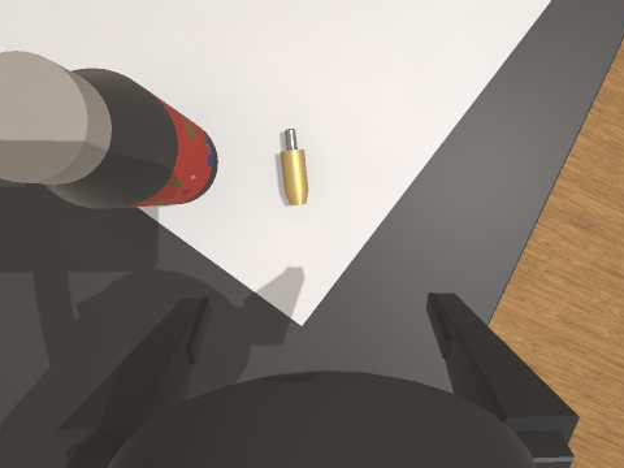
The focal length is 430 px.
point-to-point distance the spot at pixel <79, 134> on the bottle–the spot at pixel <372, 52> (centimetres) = 16.4
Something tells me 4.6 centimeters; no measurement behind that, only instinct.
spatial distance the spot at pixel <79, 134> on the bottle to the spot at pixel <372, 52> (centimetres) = 16.4
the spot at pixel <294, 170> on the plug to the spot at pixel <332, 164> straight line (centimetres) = 2.4
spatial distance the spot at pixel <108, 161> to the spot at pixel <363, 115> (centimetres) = 14.1
